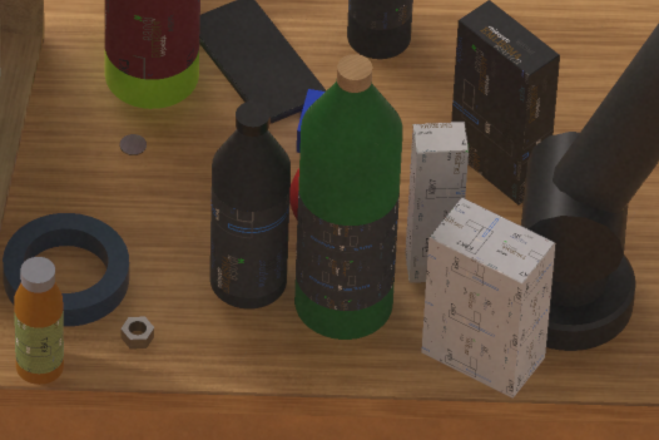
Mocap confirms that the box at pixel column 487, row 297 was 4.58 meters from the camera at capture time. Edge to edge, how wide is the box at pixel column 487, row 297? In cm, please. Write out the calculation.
Distance from the camera ≈ 458.0 cm (your figure)
Opposite edges: (426, 292), (548, 303)
Size in pixels = √((548 − 426)² + (303 − 292)²) = 122 px
Focal length ≈ 5250 px
Physical size = distance from the camera × size in pixels ÷ focal length = 458.0 × 122 ÷ 5250 = 10.6 cm
